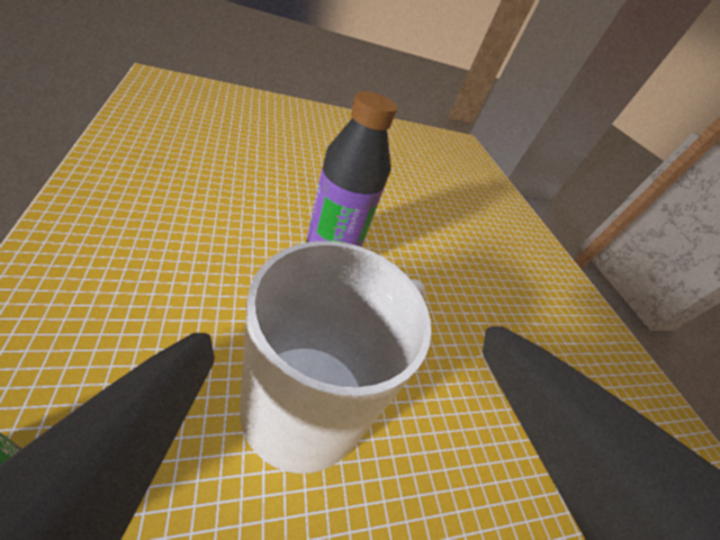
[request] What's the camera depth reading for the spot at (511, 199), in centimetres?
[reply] About 52.3 cm.
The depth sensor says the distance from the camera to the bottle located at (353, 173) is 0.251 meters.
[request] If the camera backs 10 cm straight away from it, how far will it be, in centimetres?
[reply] 35.1 cm.
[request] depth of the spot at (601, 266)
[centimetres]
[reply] About 191.4 cm.
